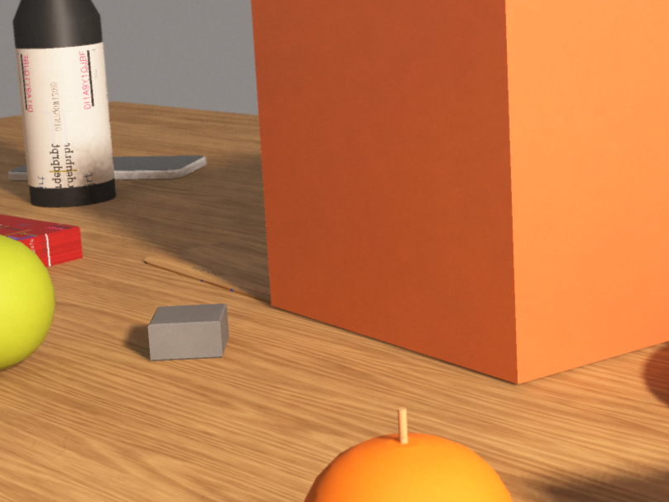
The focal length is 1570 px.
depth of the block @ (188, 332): 76 centimeters
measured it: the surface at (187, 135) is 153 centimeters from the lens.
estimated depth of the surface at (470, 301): 71 centimeters
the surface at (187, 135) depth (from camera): 153 centimeters
